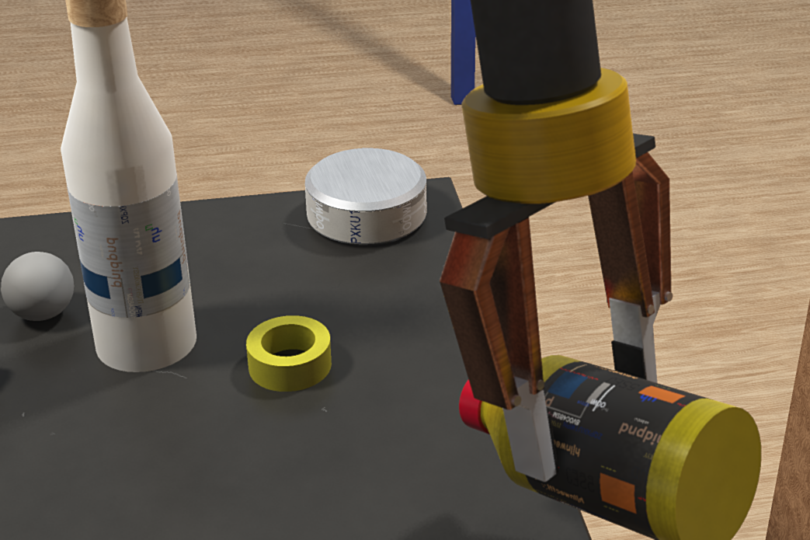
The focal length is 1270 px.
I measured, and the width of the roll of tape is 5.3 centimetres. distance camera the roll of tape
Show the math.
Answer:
Actual size = 5.3 cm, as given
Edge pixels: (247, 356), (330, 350)
Size in the image = √((330 - 247)² + (356 - 350)²) = 83 px
Distance from the camera = focal length · actual size / size in the image = 1270 · 5.3 / 83 = 81.1 cm
